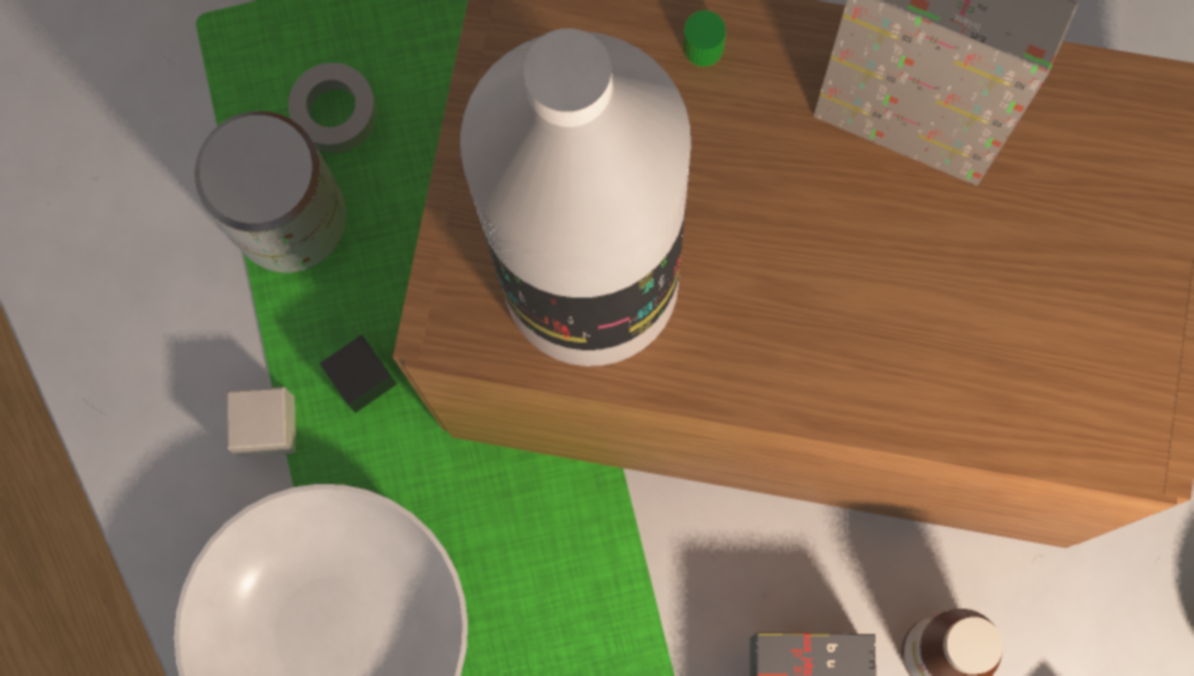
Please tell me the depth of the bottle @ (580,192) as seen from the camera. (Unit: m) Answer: Approximately 0.678 m
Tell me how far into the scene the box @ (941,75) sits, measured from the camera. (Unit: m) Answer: Approximately 0.83 m
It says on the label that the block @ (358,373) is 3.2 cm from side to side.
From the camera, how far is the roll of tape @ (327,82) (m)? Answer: Approximately 1.208 m
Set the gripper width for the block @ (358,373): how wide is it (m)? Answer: 0.032 m
